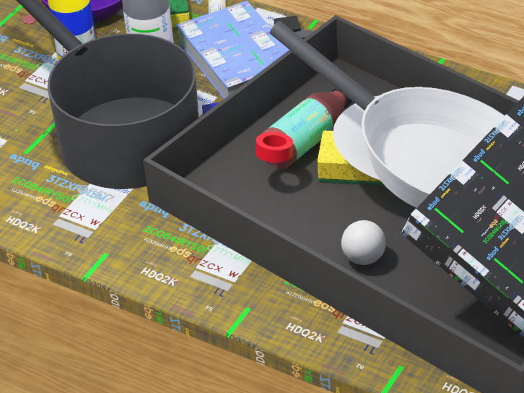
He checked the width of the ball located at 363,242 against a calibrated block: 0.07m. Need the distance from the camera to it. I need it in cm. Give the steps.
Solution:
Real size = 7.0 cm (your figure)
Edge pixels: (348, 258), (379, 227)
Apparent size = sqrt((379 - 348)^2 + (258 - 227)^2) = 44 px
Focal length ≈ 1670 px
Distance = focal length * real size / apparent size = 1670 * 7.0 / 44 = 265.7 cm
